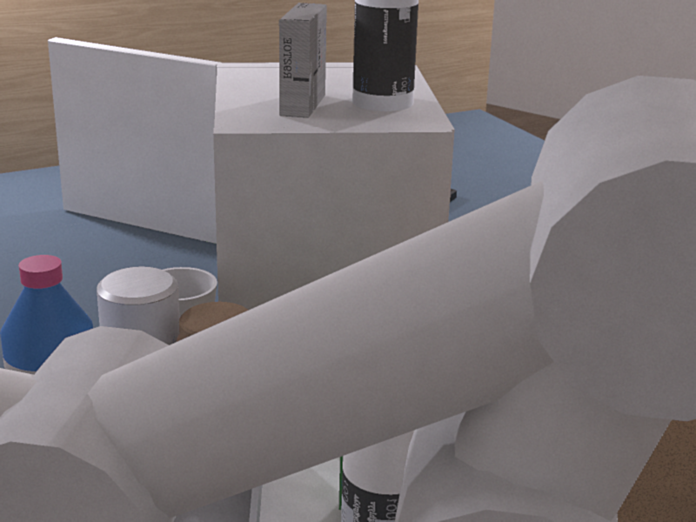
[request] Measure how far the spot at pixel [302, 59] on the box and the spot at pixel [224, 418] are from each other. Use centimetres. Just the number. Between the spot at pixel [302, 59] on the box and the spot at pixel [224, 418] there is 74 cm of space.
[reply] 74
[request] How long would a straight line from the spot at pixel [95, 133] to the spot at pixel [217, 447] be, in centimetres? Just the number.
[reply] 114.4
